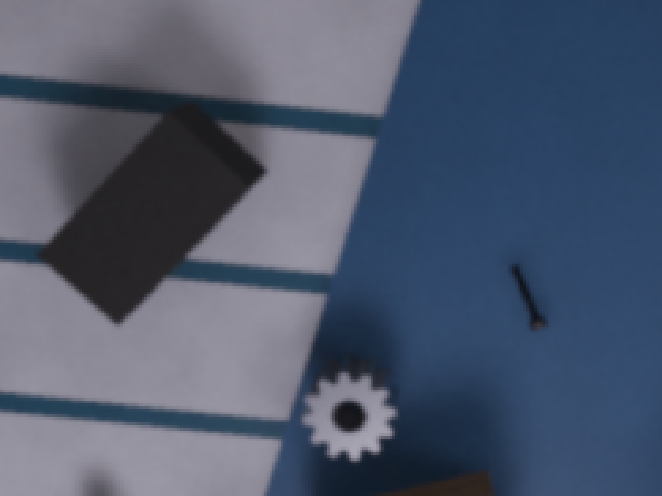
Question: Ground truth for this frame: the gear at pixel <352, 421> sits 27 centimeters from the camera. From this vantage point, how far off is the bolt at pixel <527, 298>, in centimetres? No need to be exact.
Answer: Approx. 26 centimeters

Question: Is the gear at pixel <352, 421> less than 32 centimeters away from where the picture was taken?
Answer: Yes

